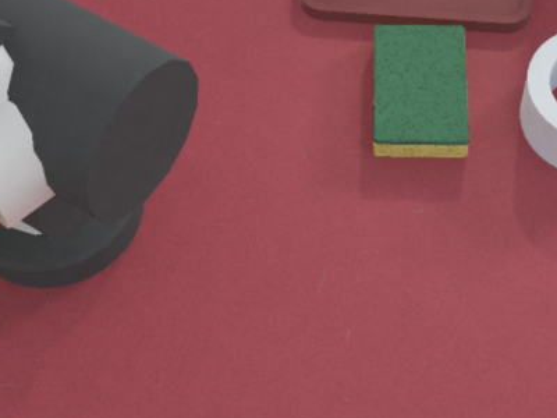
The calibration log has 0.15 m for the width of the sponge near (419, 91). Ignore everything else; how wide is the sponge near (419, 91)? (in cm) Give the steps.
True span = 15.0 cm (your figure)
So the width is 15.0 cm.
